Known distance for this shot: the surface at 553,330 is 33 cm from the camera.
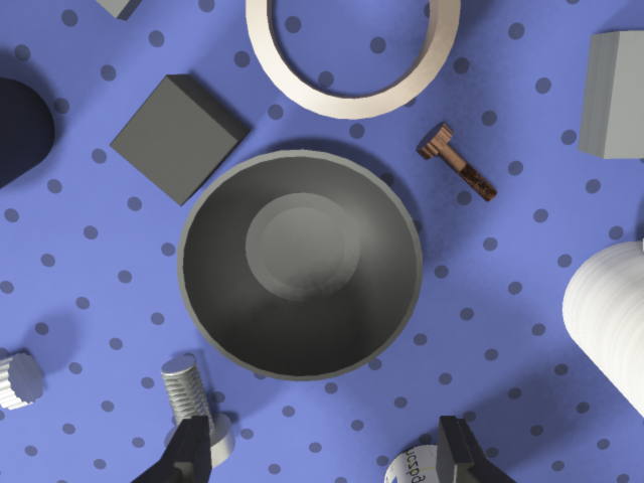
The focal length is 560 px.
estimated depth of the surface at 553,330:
33 cm
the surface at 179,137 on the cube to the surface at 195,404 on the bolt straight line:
15 cm
